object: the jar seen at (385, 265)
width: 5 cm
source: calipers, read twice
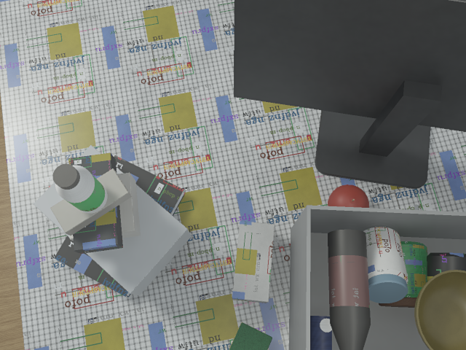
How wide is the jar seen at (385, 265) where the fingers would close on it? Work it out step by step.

Physical size = 5.0 cm, as given
There's nothing to calculate: the width is 5.0 cm.
